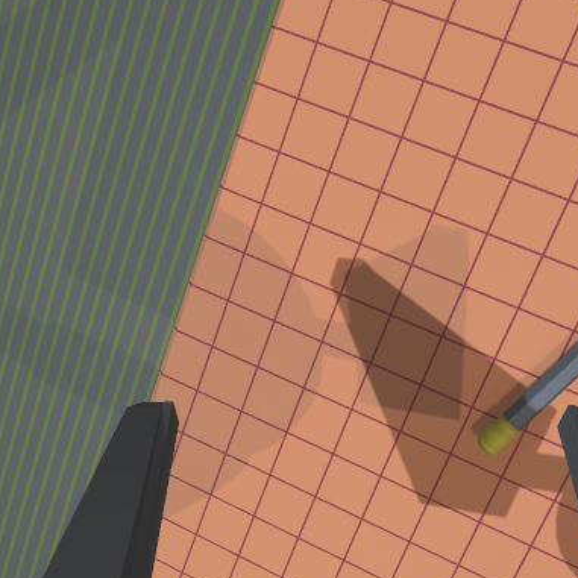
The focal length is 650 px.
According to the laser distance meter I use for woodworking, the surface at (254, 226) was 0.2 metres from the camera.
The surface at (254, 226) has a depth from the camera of 0.2 metres.
